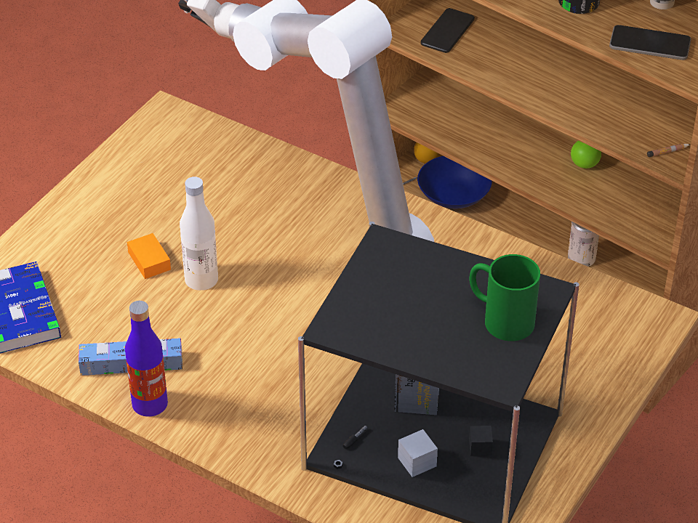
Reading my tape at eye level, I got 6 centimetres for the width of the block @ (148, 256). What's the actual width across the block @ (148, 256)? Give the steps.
True size = 6.0 cm (given)
No estimate is needed, so the answer is 6.0 cm.
